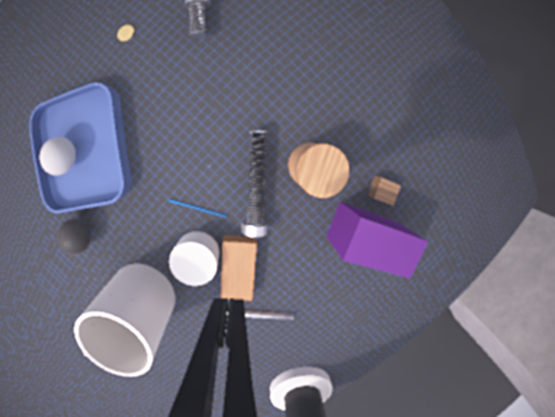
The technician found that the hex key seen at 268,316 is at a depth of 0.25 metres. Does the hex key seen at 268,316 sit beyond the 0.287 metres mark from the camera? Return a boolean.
False
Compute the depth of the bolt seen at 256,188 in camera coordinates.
Approx. 0.209 metres.
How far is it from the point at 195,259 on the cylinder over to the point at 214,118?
Approx. 0.113 metres.
